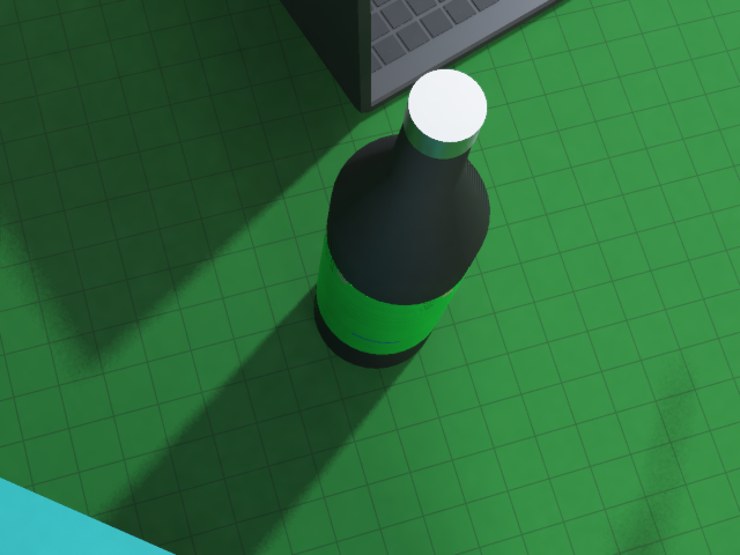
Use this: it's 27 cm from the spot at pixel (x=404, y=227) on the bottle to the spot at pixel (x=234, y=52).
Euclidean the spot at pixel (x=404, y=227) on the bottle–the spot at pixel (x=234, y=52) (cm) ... 27
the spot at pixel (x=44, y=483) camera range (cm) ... 60.5
